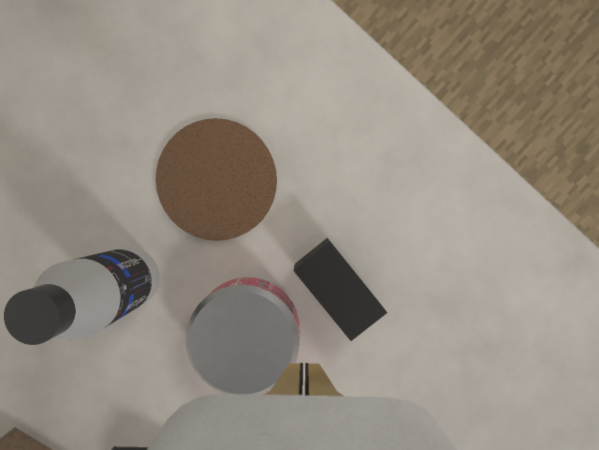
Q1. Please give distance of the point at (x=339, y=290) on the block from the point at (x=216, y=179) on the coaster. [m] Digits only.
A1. 0.13

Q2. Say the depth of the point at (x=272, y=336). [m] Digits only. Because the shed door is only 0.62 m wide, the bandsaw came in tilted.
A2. 0.249

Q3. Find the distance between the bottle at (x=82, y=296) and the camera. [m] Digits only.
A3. 0.199

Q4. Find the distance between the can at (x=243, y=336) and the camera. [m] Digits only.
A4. 0.25

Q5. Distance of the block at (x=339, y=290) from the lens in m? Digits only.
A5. 0.252

